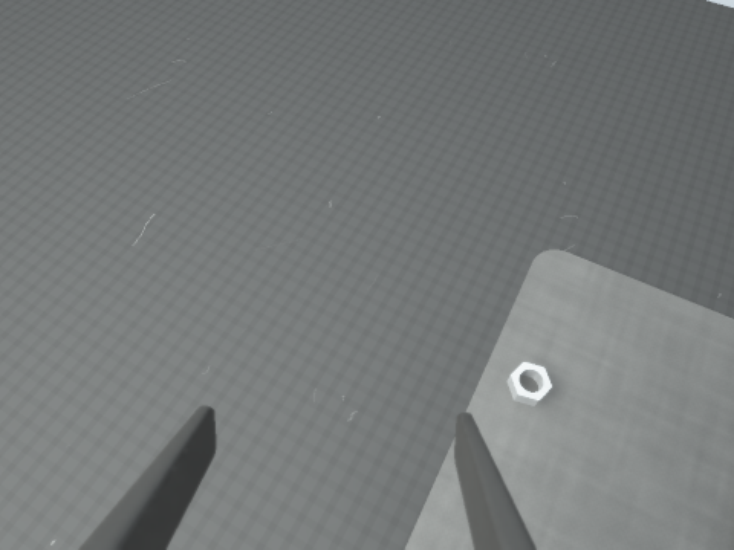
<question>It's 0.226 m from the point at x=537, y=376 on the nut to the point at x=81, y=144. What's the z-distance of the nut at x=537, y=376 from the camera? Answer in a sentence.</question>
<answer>The depth is 0.19 m.</answer>
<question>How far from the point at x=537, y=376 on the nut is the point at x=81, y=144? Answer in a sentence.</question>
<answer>It comes to 0.226 m.</answer>
